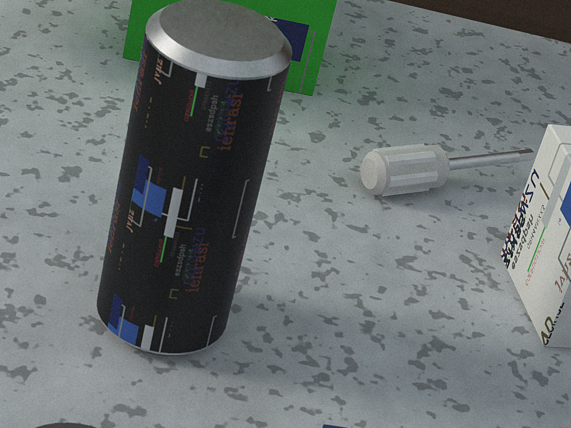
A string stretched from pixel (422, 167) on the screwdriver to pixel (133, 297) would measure 7.8 inches.
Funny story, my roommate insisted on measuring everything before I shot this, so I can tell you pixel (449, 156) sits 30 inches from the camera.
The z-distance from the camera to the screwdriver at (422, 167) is 28 inches.
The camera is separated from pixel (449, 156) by 30 inches.
